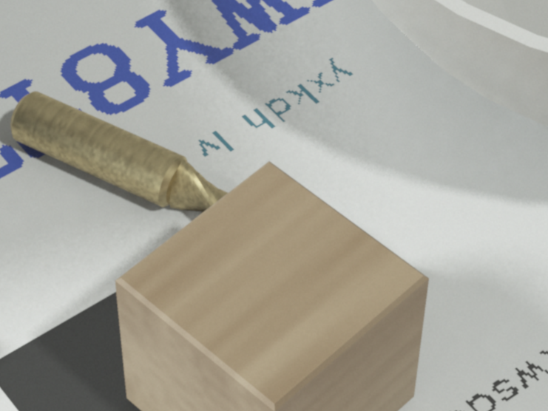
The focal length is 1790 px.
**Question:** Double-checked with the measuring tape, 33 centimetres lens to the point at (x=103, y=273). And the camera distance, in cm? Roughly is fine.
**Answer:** 33 centimetres

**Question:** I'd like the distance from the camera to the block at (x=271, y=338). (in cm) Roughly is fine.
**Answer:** 28 centimetres

